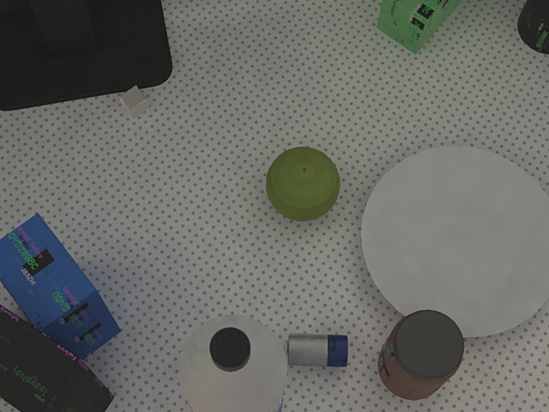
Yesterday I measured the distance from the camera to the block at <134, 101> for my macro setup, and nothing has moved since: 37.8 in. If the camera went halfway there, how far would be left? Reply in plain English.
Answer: That would be 18.9 in.
